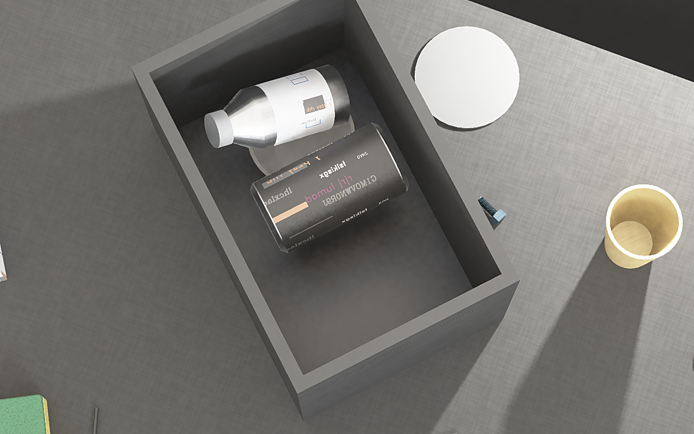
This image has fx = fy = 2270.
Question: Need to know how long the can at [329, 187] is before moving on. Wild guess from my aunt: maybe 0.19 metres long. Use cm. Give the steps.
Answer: Distance: about 189.6 cm
Edges: (265, 220), (395, 154)
Span in pixels = sqrt((395 - 265)^2 + (220 - 154)^2) = 146 px
Actual span = distance * span in pixels / focal length = 189.6 * 146 / 2270 = 12.2 cm
